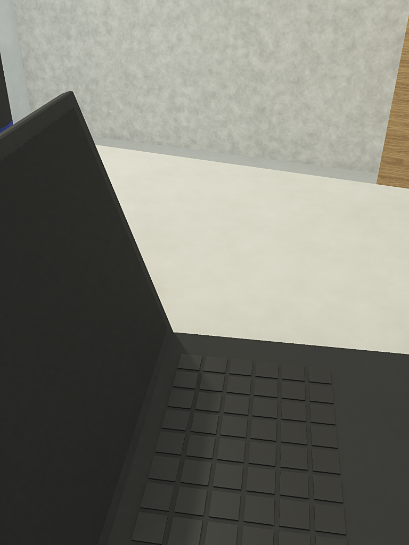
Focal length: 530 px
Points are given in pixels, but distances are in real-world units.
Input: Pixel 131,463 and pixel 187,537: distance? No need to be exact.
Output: 0.06 m
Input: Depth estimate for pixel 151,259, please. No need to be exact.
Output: 0.55 m
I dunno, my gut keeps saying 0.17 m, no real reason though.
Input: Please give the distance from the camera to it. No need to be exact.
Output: 0.55 m
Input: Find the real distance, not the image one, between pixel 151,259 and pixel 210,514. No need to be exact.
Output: 0.3 m
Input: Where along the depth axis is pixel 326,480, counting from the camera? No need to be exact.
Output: 0.31 m
